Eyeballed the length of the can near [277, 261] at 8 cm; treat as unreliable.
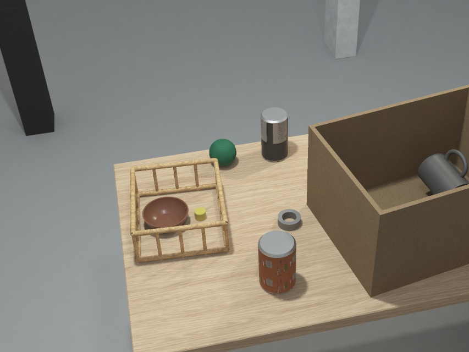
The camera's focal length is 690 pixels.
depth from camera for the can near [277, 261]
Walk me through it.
Real span ≈ 12.6 cm
Edge pixels: (277, 230), (277, 293)
Span in pixels = 293 − 230 = 63 px
Depth = focal length × real span / span in pixels = 690 × 12.6 / 63 = 138.0 cm
